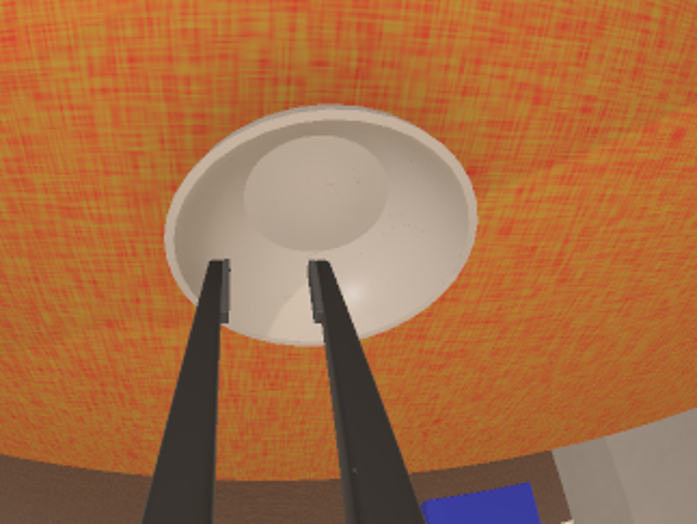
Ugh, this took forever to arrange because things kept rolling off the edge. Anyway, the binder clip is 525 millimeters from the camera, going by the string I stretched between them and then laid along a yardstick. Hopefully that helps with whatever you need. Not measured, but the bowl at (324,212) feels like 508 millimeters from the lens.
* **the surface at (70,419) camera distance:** 285 millimeters
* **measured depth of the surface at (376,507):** 102 millimeters
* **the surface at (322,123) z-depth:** 149 millimeters
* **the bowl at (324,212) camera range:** 180 millimeters
